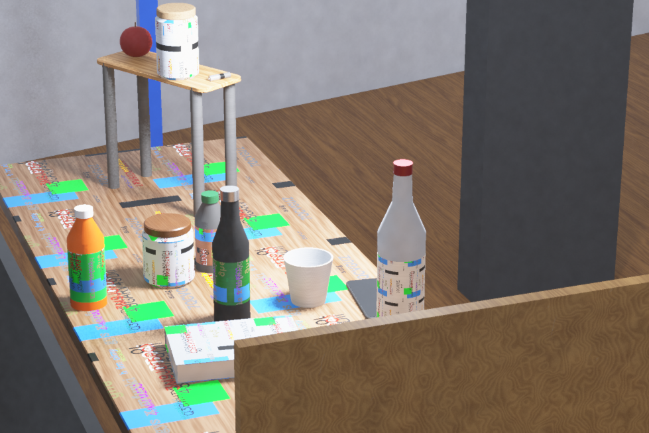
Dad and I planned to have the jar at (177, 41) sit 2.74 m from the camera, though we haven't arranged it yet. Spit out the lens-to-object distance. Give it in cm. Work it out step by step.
Actual size ~ 7.8 cm
Edges: (155, 42), (198, 40)
Size in pixels = sqrt((198 - 155)**2 + (42 - 40)**2) = 43 px
Focal length ~ 1720 px
Depth = focal length * actual size / size in pixels = 1720 * 7.8 / 43 = 312.0 cm
